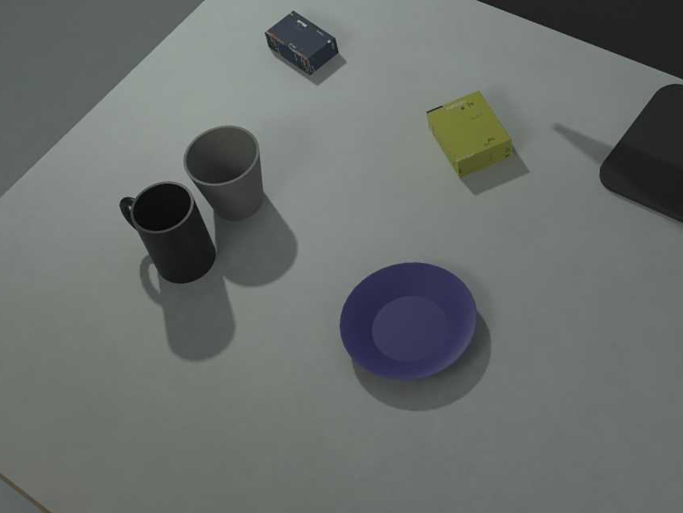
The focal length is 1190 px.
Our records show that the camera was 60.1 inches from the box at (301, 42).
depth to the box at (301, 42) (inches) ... 60.1
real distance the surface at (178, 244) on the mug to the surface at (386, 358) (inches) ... 10.3
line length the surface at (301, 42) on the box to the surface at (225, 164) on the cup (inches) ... 8.3
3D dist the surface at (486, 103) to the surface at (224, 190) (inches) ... 12.9
